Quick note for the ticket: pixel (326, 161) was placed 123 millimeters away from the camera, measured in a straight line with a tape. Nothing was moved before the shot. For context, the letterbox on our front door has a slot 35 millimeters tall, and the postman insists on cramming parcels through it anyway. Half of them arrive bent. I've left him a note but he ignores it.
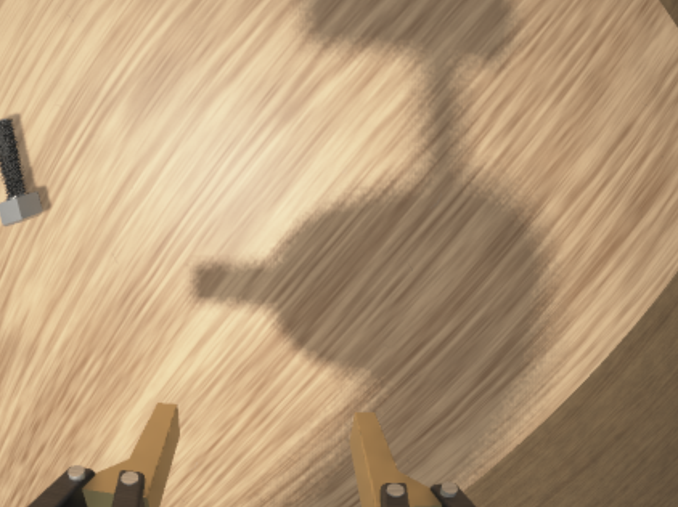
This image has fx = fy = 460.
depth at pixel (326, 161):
123 millimeters
